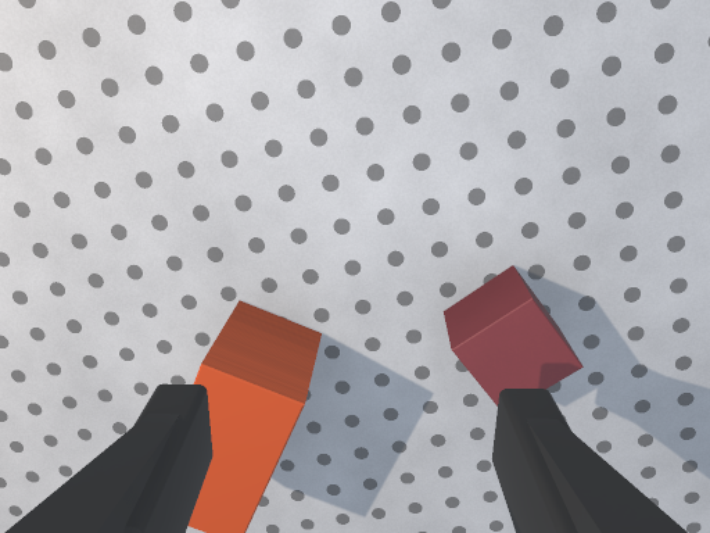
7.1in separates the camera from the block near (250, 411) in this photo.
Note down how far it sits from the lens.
7.1in

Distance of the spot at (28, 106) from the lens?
7.9in

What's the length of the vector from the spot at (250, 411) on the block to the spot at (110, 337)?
3.3in

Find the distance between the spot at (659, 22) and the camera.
7.1in

